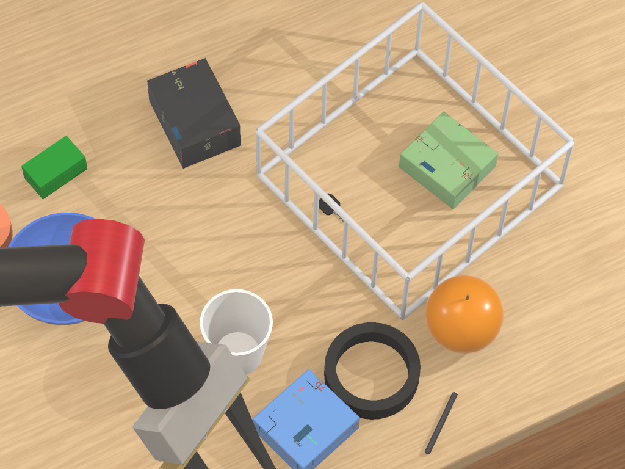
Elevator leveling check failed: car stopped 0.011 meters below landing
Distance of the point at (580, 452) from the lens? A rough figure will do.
2.9 meters.
